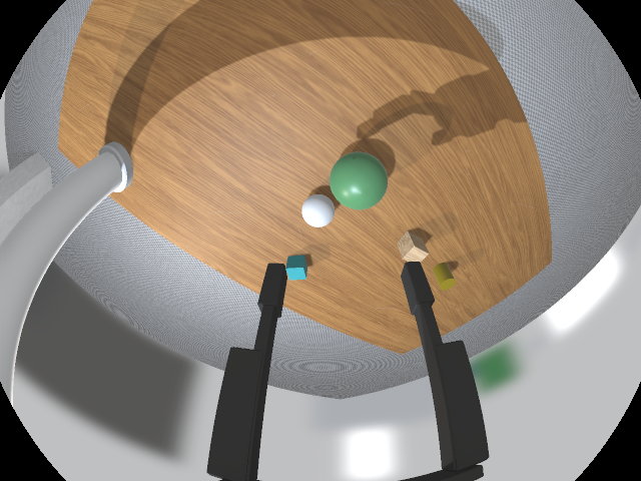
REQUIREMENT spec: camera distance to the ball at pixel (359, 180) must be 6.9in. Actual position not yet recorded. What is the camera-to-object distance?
8.2in.
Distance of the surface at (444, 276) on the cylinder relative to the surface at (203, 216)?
16.6in.
